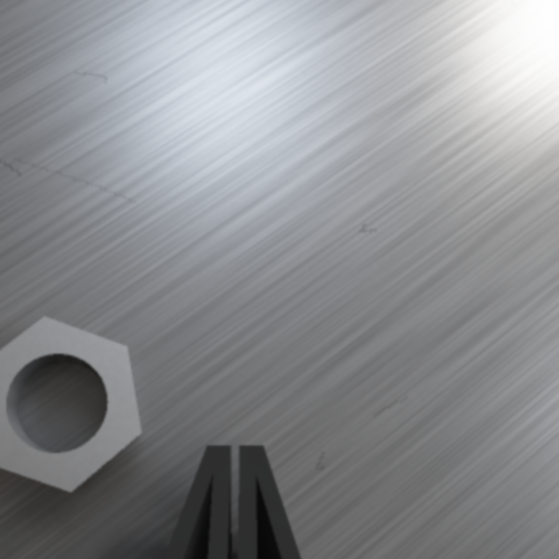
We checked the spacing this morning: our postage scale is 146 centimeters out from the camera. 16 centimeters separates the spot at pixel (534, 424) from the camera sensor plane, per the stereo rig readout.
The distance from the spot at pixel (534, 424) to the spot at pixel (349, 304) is 5 centimeters.
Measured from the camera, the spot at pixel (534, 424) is 16 centimeters away.
